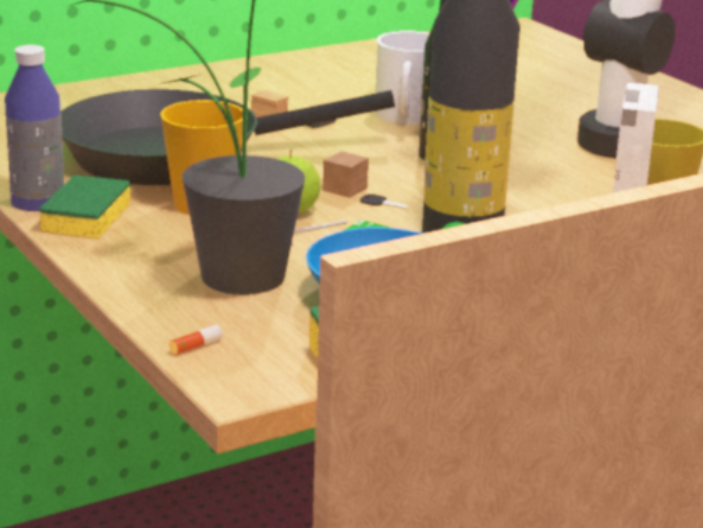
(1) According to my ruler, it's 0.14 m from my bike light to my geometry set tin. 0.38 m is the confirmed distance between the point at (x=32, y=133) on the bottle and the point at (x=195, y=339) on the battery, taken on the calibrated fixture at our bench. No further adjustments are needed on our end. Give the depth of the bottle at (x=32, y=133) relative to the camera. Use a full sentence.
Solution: Relative to the camera, the bottle at (x=32, y=133) sits at a depth of 1.66 m.
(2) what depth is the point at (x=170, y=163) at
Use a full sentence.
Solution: Measured from the camera, the point at (x=170, y=163) is 1.69 m away.
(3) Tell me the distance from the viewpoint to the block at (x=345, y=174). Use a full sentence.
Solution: The camera sees the block at (x=345, y=174) at a depth of 1.75 m.
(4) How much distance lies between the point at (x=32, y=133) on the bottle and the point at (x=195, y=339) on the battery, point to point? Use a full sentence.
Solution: Taking depth into account, the point at (x=32, y=133) on the bottle and the point at (x=195, y=339) on the battery are 0.38 m apart.
